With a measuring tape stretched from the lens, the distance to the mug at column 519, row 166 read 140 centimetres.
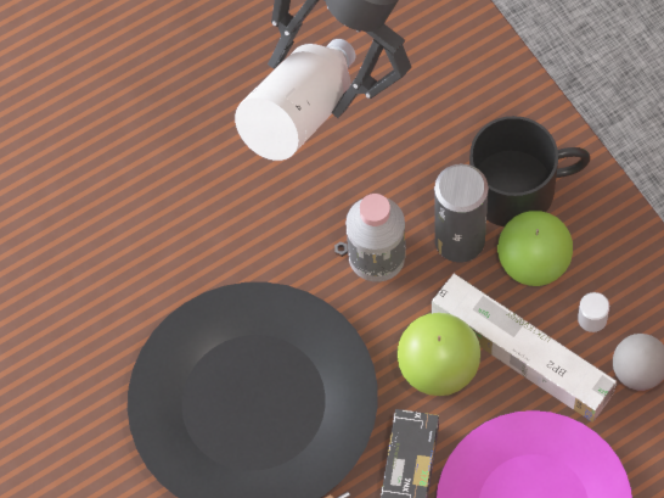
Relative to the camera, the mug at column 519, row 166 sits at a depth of 140 centimetres.
